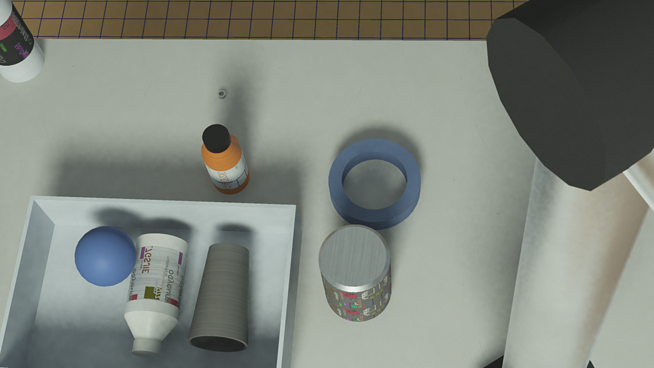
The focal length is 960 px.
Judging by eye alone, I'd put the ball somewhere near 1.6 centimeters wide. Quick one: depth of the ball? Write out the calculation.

Physical size ≈ 6.4 cm
Endpoints: (74, 256), (136, 256)
Size in the image = 136 - 74 = 62 px
Distance = focal length × physical size / size in the image = 960 × 6.4 / 62 = 99.1 cm
